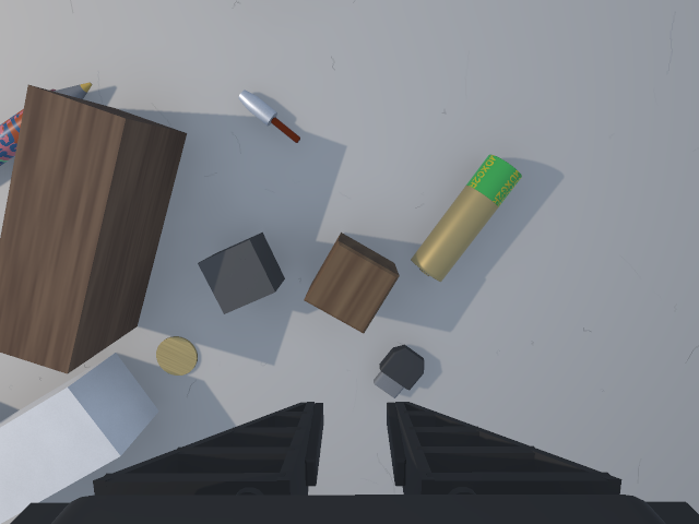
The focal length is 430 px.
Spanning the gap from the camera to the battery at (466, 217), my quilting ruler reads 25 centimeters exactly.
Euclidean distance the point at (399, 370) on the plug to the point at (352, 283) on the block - 7.8 centimeters
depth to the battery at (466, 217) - 25 centimeters
